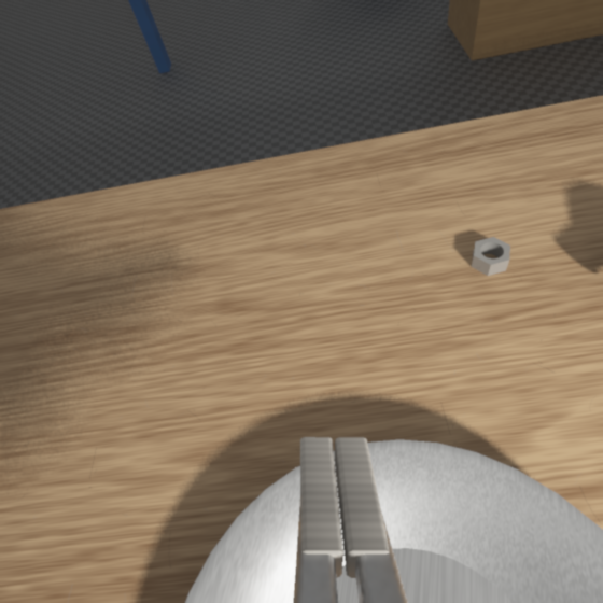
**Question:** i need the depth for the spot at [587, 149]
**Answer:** About 30 cm

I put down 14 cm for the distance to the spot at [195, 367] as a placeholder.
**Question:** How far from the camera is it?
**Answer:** About 24.9 cm

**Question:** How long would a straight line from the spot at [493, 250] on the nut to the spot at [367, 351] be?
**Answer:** About 10 cm

